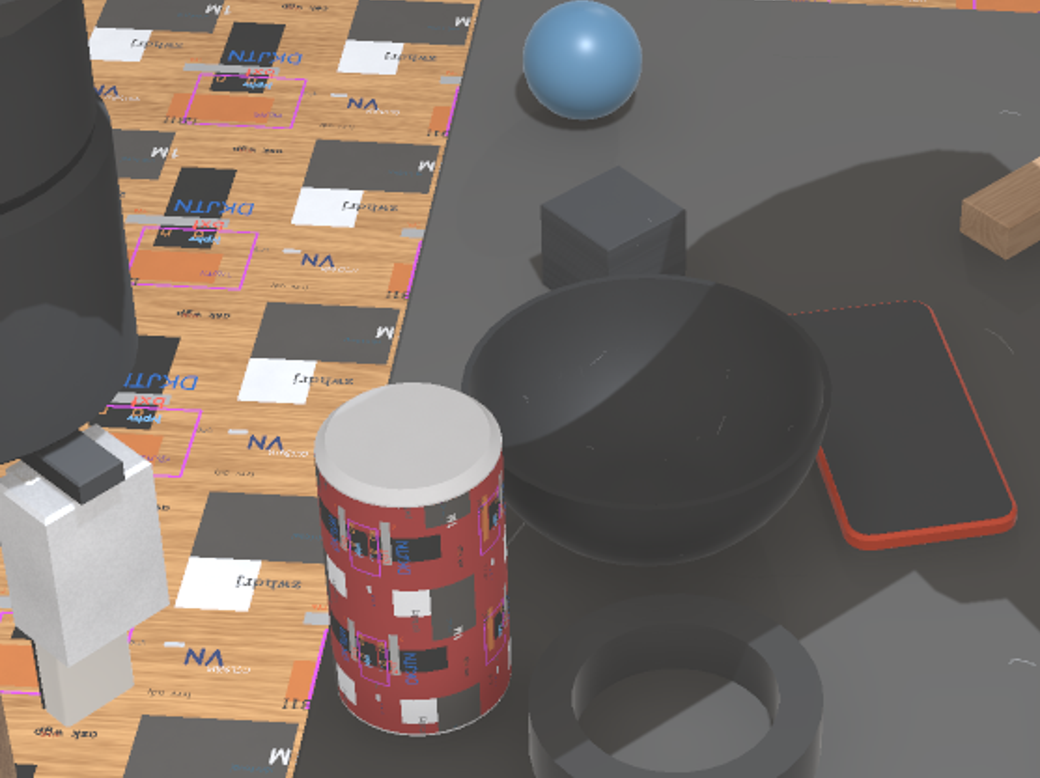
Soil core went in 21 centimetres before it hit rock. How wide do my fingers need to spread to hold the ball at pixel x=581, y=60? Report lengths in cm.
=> 6 centimetres
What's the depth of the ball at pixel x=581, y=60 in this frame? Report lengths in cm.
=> 137 centimetres
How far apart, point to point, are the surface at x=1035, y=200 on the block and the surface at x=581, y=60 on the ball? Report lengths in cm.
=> 22 centimetres
